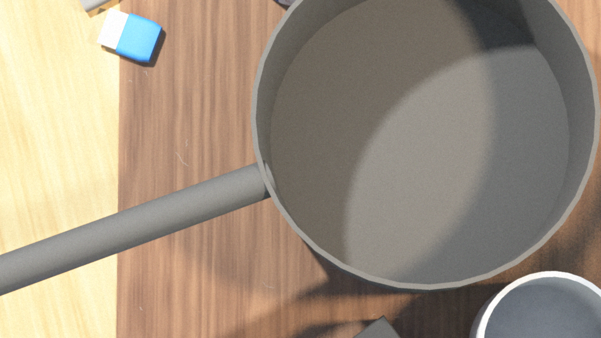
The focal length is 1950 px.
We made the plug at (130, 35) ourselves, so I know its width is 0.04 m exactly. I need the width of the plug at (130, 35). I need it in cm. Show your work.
Physical size = 4.0 cm (given)
Answer: 4.0 cm
